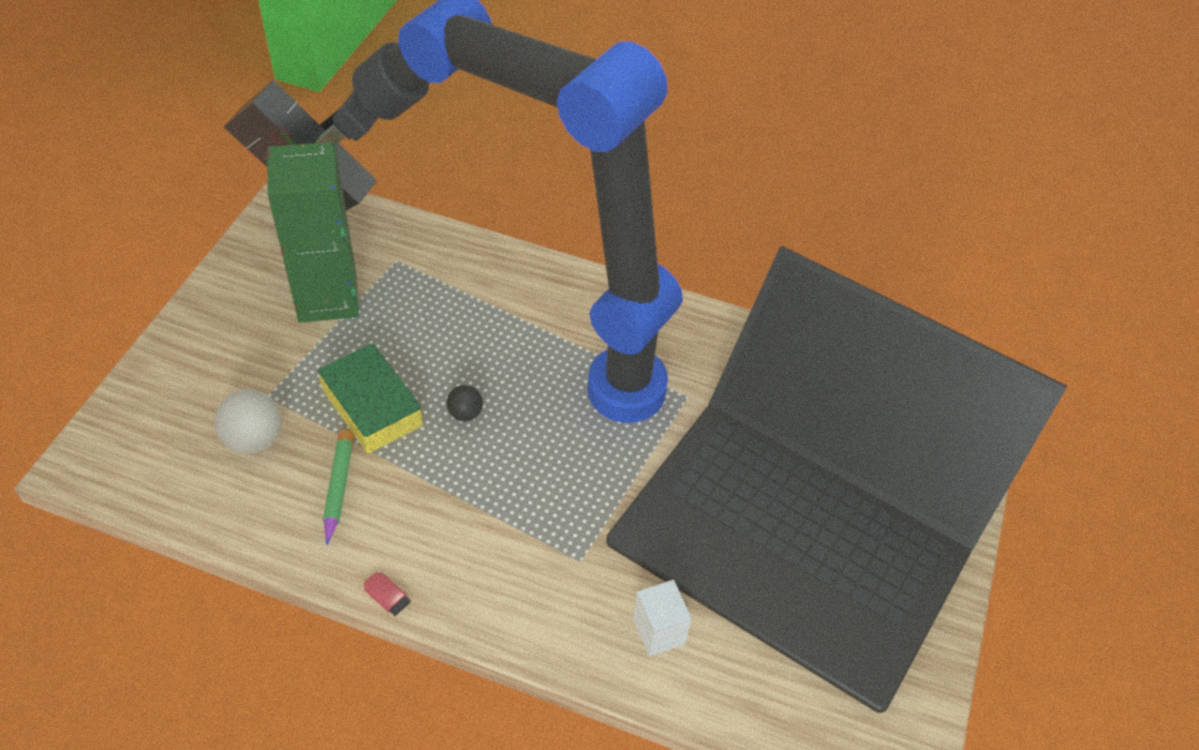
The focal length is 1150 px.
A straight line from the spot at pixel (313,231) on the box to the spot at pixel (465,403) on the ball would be 10 inches long.
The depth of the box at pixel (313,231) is 48 inches.
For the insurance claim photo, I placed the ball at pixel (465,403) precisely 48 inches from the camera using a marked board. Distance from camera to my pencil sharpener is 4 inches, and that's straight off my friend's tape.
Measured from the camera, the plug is 44 inches away.
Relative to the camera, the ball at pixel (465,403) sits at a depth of 48 inches.
